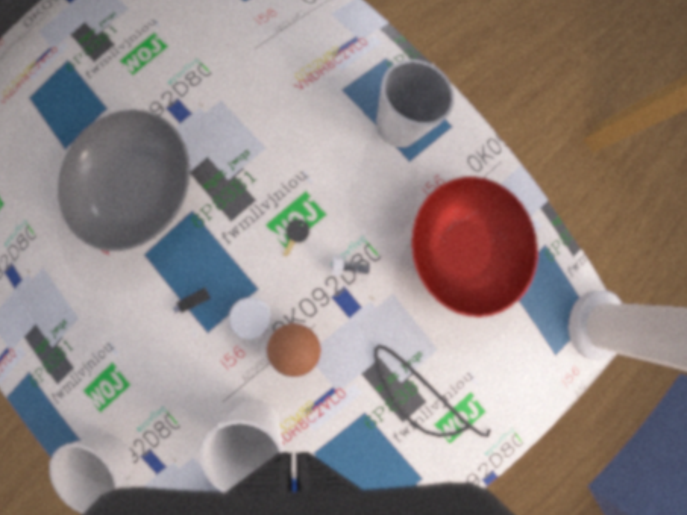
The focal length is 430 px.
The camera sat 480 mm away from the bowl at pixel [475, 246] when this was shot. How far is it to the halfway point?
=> 240 mm
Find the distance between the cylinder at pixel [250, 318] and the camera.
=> 430 mm
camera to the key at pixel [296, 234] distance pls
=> 461 mm
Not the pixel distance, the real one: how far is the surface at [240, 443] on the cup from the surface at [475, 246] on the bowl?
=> 347 mm
